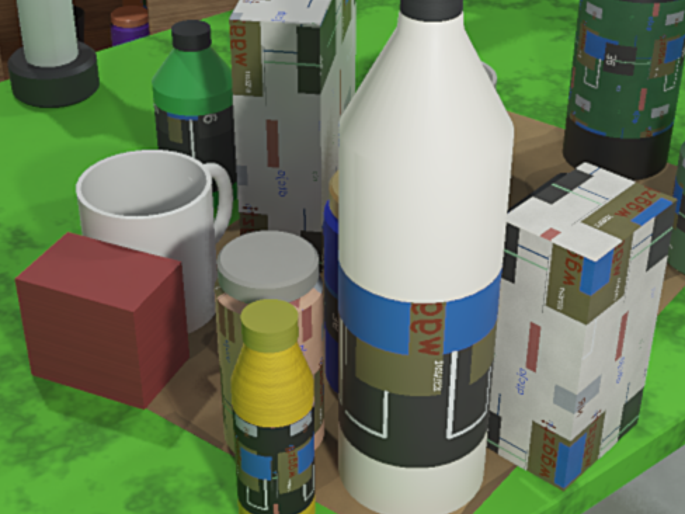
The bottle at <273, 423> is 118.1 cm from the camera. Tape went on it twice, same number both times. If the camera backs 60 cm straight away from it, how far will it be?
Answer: 178.1 cm
